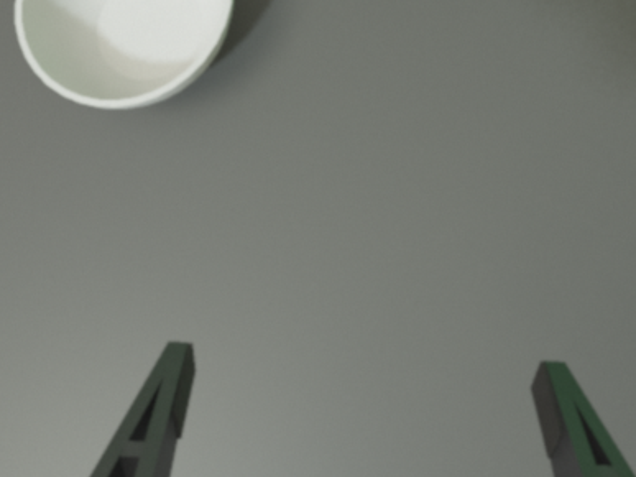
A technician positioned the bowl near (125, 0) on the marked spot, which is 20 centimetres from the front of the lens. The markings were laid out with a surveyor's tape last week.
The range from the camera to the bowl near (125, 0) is 20 centimetres.
